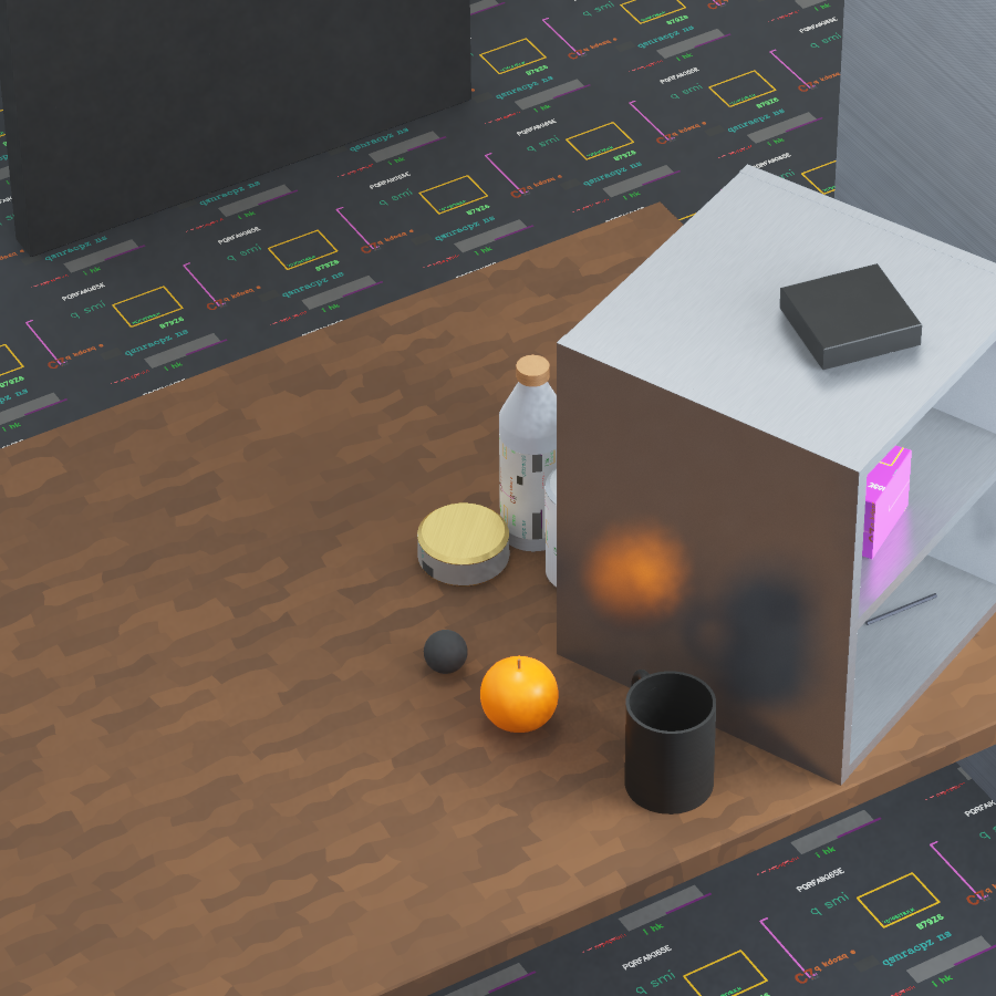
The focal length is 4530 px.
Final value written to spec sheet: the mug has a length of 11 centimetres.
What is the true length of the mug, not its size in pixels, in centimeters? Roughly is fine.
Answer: 11
